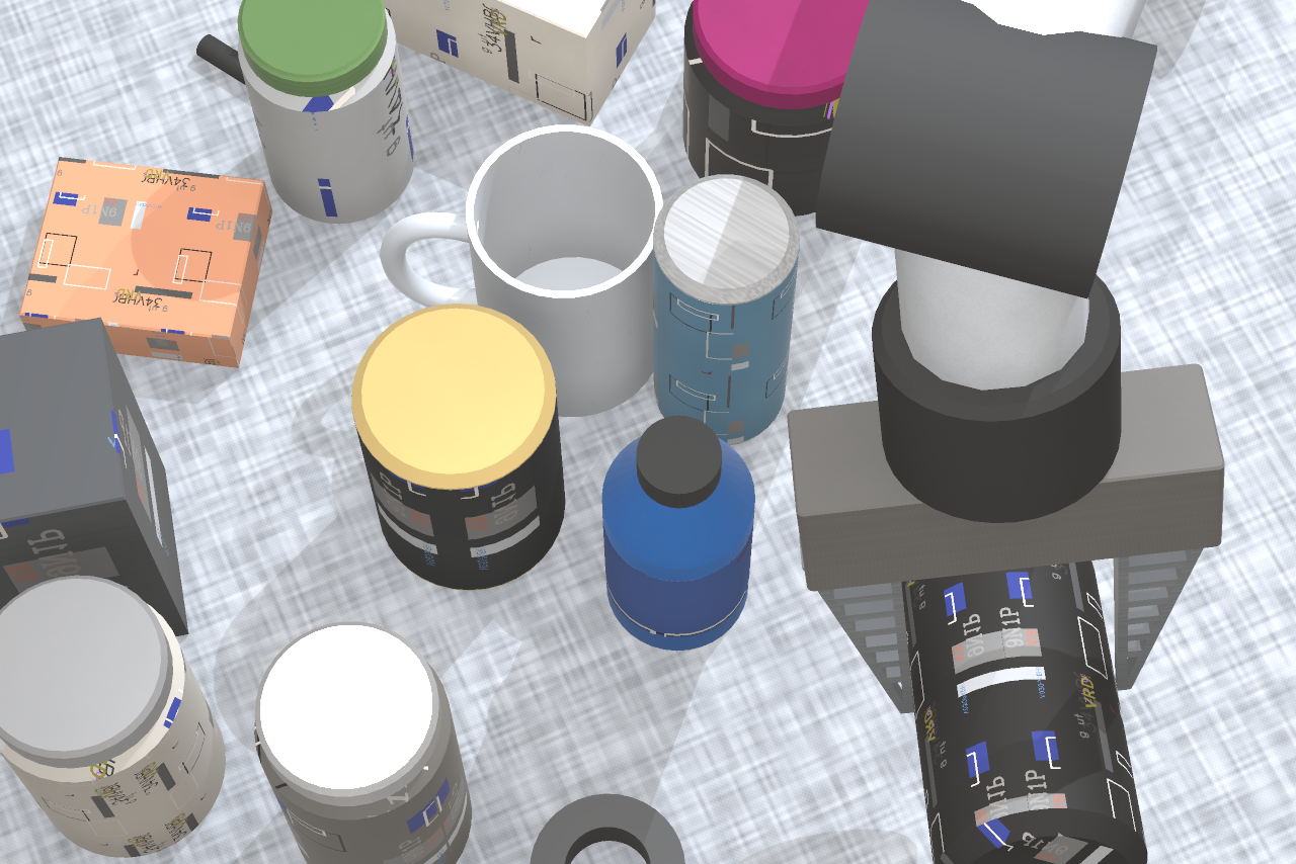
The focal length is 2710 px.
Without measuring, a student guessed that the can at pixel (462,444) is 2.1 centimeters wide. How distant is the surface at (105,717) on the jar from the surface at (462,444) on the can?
approximately 15.8 centimeters
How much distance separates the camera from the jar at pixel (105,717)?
approximately 91.2 centimeters
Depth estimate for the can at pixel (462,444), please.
approximately 96.7 centimeters
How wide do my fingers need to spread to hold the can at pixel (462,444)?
approximately 7.2 centimeters
